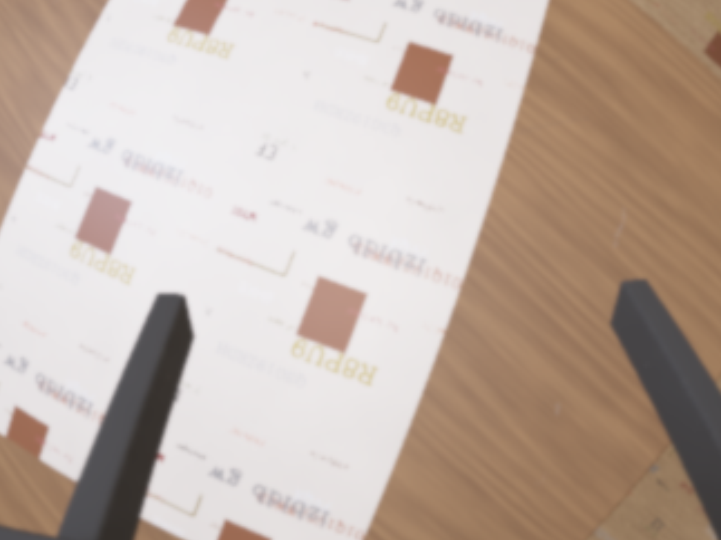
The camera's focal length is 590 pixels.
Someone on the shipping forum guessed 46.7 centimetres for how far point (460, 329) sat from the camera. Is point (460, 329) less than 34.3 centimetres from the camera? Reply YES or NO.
YES
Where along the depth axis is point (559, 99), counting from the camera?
24.5 centimetres
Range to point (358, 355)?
23.8 centimetres
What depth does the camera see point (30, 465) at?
24 centimetres
